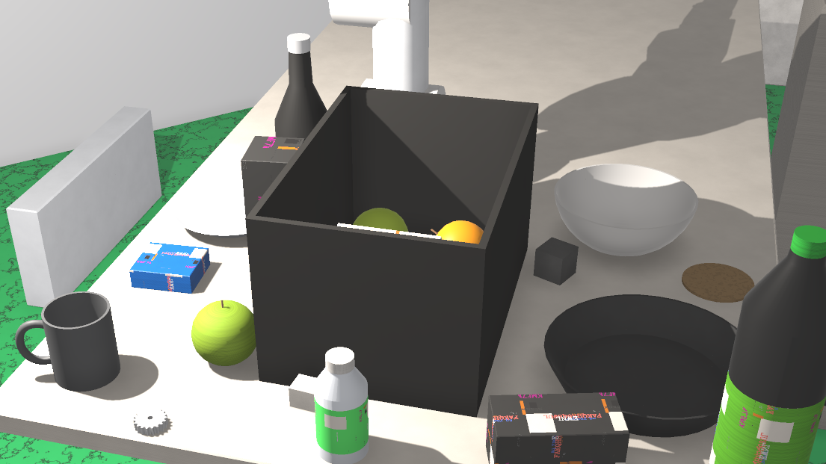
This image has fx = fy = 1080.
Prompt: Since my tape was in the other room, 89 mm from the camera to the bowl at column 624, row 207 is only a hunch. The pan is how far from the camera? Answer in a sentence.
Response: The camera is separated from the pan by 1285 mm.

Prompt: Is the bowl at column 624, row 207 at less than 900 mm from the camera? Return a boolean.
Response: false

